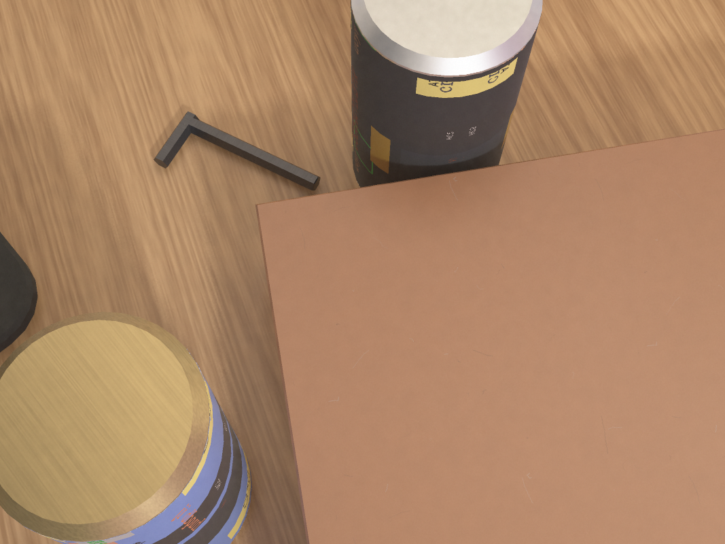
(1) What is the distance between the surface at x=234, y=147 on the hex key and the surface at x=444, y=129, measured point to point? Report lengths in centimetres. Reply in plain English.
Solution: ~12.4 cm
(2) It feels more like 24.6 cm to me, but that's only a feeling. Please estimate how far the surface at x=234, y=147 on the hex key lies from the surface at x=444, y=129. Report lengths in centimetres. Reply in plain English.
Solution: I'd say 12.4 cm.
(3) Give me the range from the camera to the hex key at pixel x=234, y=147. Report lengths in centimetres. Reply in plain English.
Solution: I'd say 42.4 cm.
